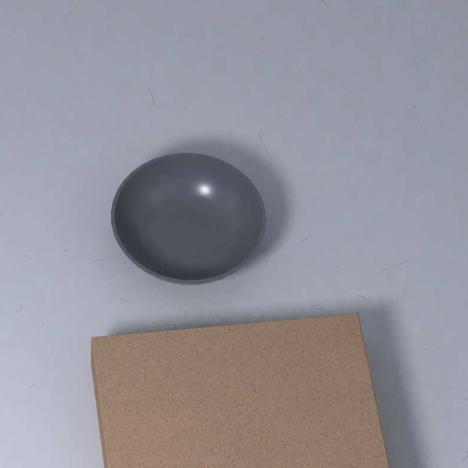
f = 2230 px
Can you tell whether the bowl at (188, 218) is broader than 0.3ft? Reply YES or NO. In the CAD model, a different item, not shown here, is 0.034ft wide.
YES

